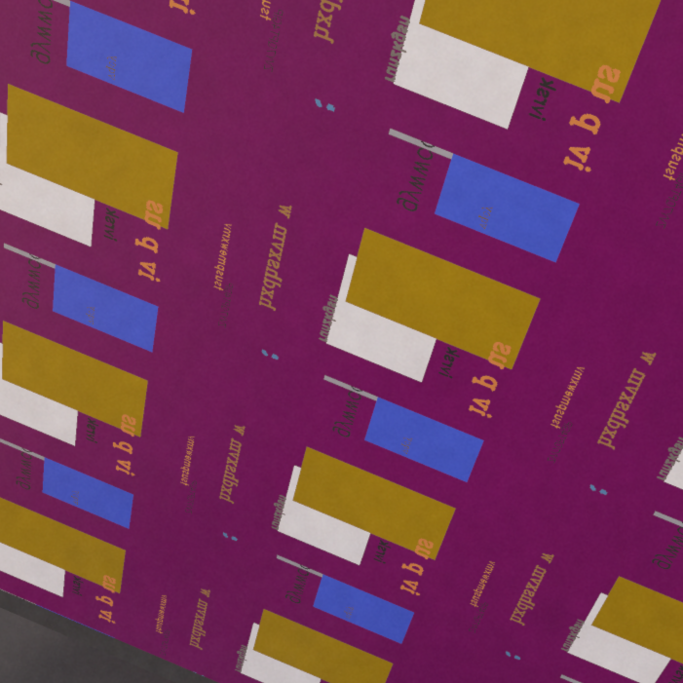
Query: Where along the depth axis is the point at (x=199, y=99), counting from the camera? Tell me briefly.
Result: 31.4 cm, roughly.
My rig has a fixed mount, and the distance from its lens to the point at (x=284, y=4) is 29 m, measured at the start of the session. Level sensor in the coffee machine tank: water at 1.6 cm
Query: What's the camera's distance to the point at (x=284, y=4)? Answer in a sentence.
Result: About 29 cm, going by the photo. Is 29 m a typo?
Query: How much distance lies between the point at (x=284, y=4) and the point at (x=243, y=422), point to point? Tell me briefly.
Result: Somewhere around 11.6 cm.
